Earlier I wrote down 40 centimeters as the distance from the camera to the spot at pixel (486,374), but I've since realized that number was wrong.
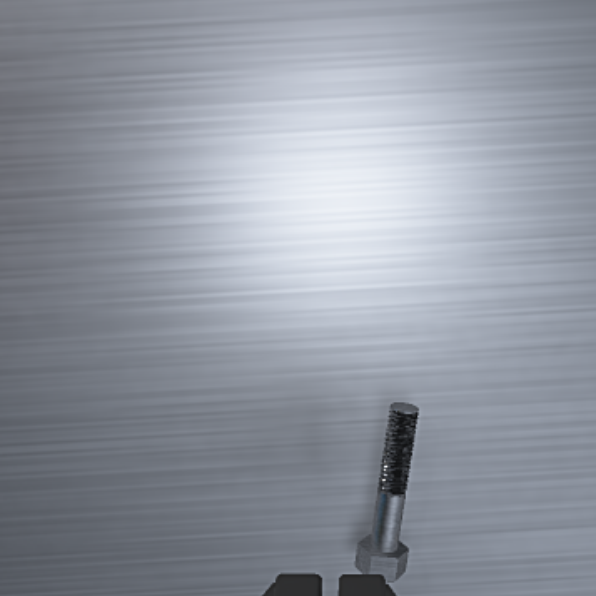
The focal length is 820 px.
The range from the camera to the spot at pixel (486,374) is 16.3 centimeters.
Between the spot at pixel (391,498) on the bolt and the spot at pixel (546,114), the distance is 7.9 centimeters.
